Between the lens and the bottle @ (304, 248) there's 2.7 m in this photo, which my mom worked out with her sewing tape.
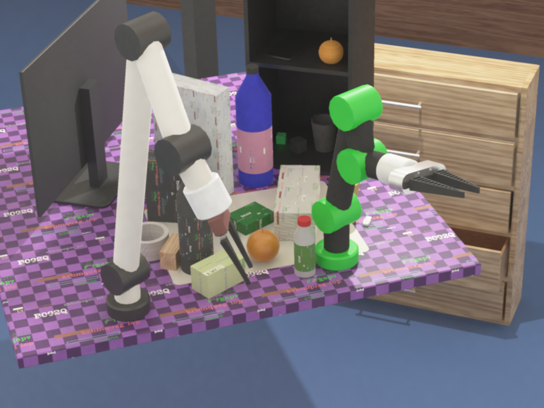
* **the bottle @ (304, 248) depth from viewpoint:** 2.7 m
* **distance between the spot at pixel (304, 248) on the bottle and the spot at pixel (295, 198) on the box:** 0.2 m
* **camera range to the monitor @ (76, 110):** 2.9 m
